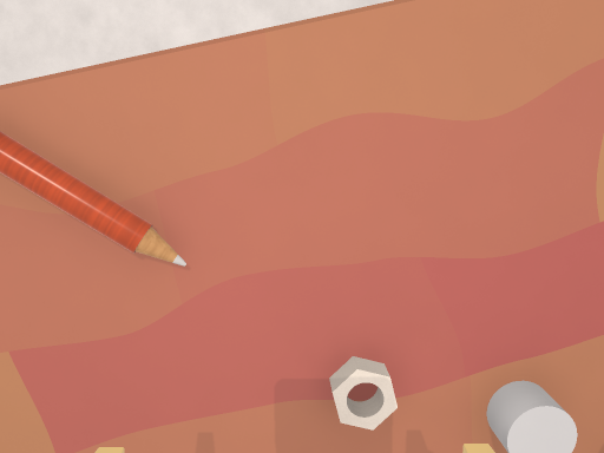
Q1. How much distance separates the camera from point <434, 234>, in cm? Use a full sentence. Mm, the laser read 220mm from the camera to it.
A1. Seen from the camera, point <434, 234> lies at a depth of 22 cm.

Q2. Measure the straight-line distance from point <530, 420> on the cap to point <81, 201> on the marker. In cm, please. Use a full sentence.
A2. The Euclidean distance from point <530, 420> on the cap to point <81, 201> on the marker measures 18.8 cm.

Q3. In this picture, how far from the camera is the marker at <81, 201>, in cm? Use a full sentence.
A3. The z-distance from the camera to the marker at <81, 201> is 19.8 cm.

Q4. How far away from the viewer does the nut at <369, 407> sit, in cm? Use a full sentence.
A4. Measured from the camera, the nut at <369, 407> is 22.6 cm away.

